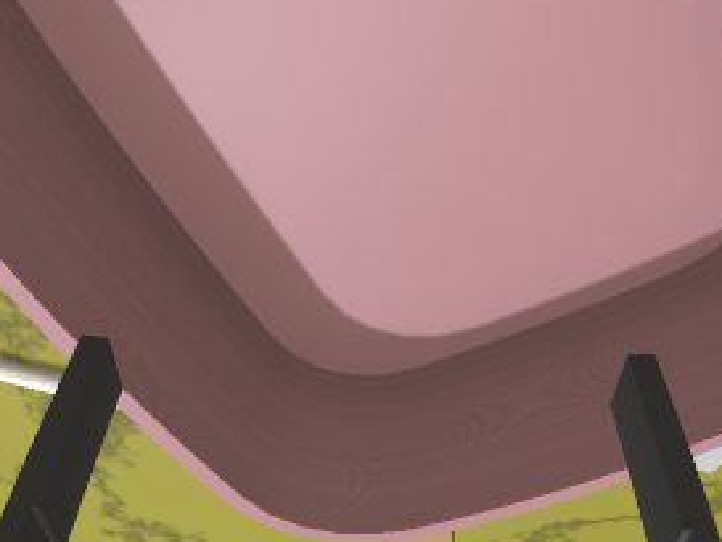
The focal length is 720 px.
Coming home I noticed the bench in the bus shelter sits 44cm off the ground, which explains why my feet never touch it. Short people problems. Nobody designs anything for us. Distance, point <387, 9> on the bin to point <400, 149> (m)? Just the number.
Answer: 0.05
